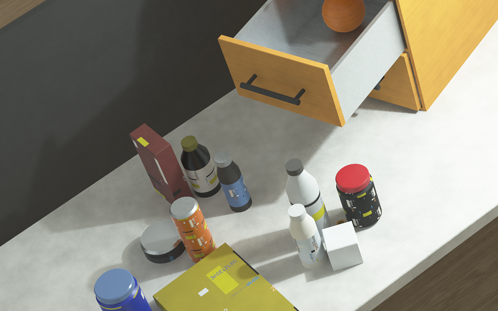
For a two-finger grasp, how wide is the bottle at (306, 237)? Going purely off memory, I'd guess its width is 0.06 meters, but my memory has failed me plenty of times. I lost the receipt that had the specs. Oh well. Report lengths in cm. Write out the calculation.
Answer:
Depth ≈ 239.3 cm
Endpoints: (293, 240), (318, 231)
Span in the image = √((318 − 293)² + (240 − 231)²) = 27 px
Focal length ≈ 1370 px
Real span = depth × span in the image ÷ focal length = 239.3 × 27 ÷ 1370 = 4.7 cm
